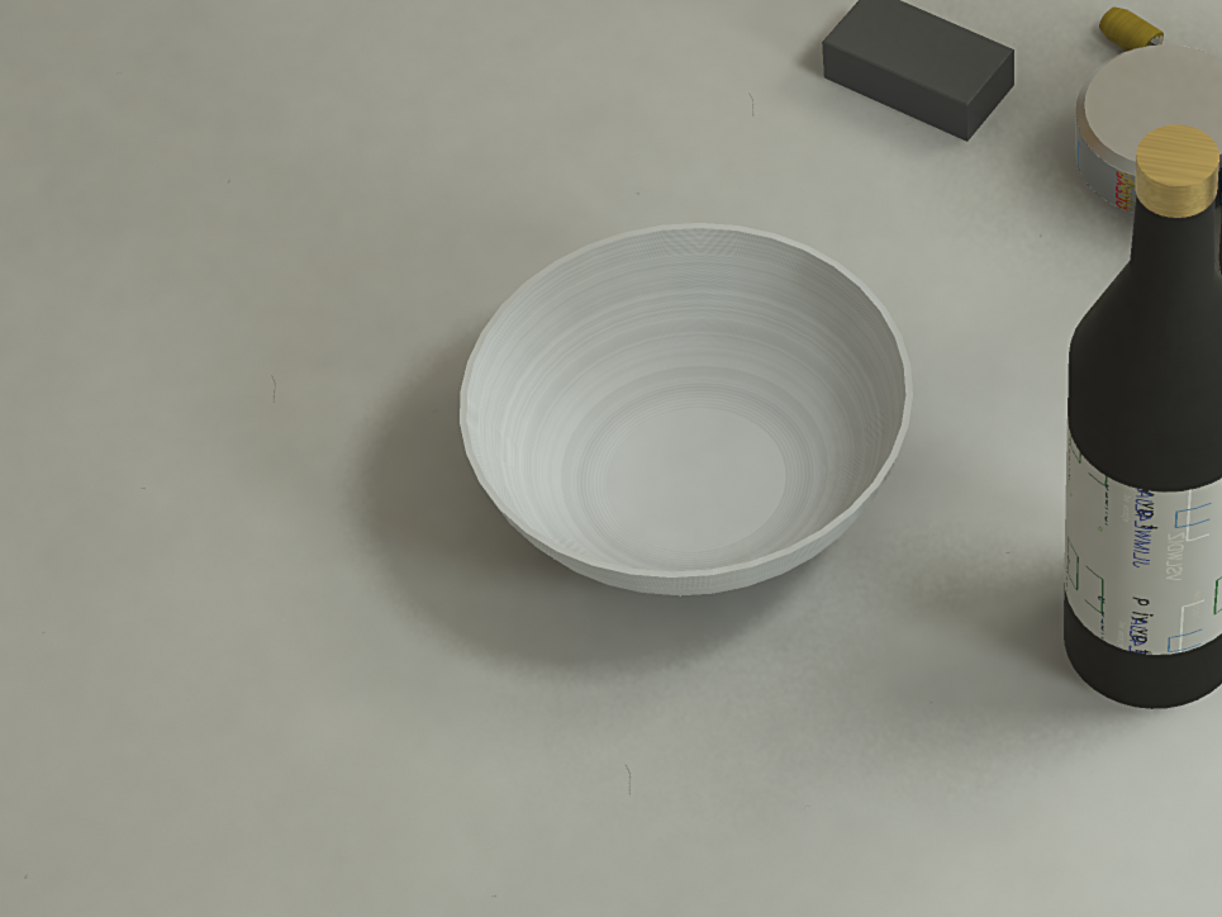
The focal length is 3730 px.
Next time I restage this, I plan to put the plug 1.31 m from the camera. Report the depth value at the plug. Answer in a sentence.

Its depth is about 1.78 m.

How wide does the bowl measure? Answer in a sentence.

It's about 0.19 m across.

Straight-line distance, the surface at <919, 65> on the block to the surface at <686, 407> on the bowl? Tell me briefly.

Straight line: 0.21 m.

